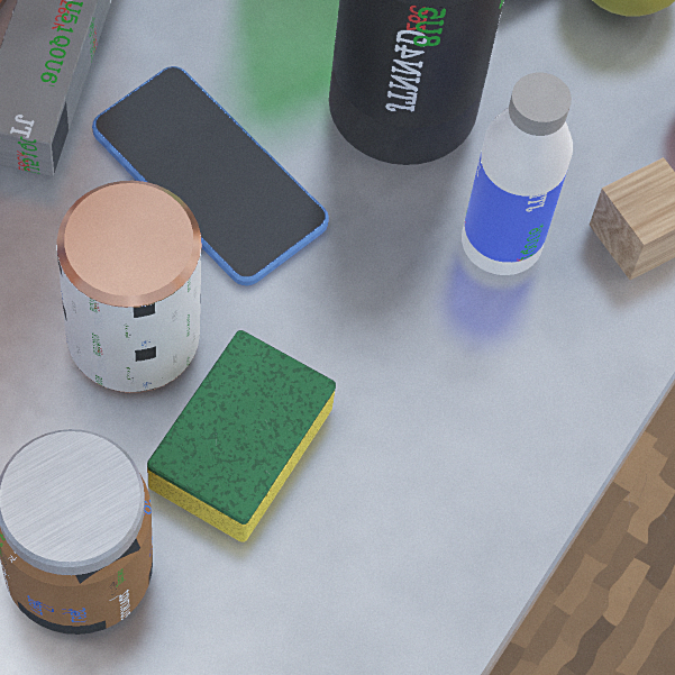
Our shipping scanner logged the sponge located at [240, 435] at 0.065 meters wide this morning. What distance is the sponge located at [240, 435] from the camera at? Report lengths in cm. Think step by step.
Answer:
Actual size ≈ 6.5 cm (your figure)
Opposite edges: (190, 400), (292, 467)
Size in pixels = √((292 − 190)² + (467 − 400)²) = 122 px
Focal length ≈ 2120 px
Distance from the camera = focal length × actual size / size in pixels = 2120 × 6.5 / 122 = 113.0 cm
